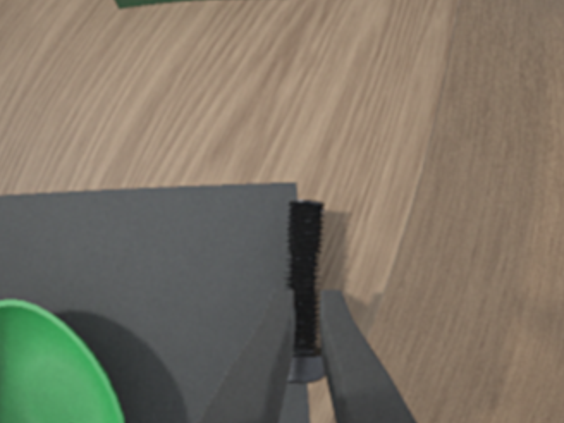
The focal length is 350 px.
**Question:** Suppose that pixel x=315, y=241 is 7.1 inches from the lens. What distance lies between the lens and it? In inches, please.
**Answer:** It's 7.1 inches, as stated.

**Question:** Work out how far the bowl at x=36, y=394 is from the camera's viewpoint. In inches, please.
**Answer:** That's 6.8 inches.

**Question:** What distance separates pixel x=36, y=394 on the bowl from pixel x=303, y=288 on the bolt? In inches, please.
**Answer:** Straight line: 7.8 inches.

